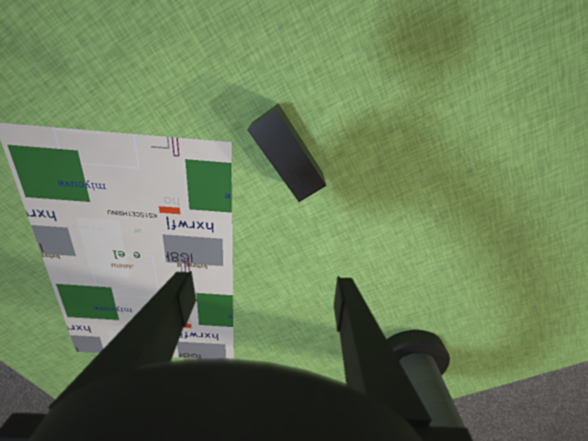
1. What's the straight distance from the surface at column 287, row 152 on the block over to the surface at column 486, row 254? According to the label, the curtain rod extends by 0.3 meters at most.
It's about 0.252 meters.
